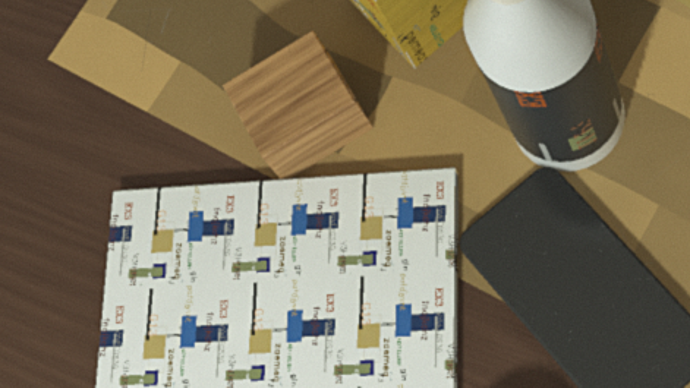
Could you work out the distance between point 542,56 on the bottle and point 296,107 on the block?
19 cm
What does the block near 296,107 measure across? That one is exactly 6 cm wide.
6 cm
